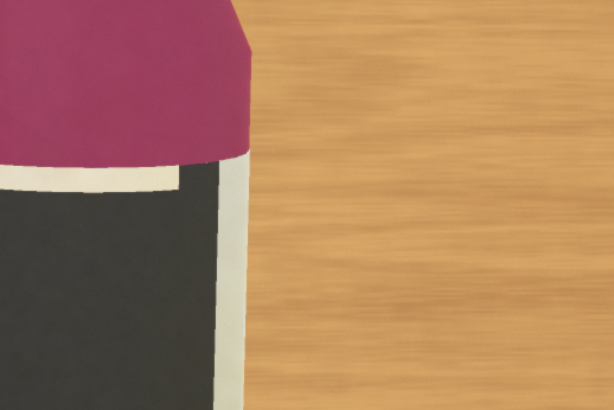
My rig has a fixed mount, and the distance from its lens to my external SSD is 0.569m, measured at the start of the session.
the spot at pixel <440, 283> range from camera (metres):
3.011
